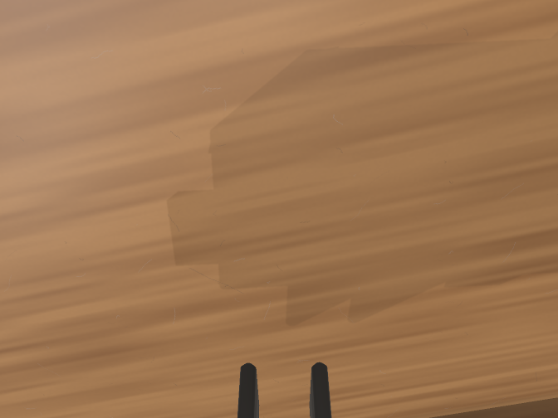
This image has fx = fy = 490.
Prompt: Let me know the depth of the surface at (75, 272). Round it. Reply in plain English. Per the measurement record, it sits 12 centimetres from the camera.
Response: The scene depth at the surface at (75, 272) is 12 centimetres.

